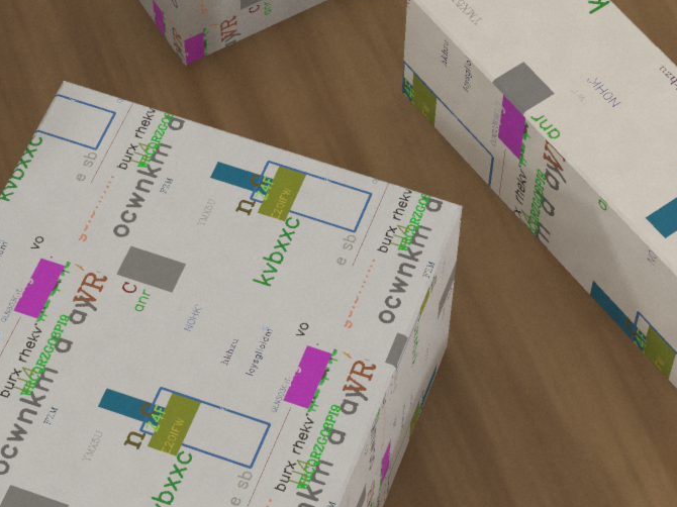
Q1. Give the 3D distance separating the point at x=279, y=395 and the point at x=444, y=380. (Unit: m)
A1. About 0.084 m

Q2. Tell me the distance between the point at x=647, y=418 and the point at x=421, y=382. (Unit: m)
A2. About 0.058 m

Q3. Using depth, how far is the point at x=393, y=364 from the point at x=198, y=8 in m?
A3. About 0.143 m

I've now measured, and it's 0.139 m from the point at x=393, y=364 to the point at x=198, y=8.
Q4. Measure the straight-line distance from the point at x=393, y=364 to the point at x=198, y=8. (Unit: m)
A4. 0.139 m

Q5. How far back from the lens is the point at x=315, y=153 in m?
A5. About 0.532 m

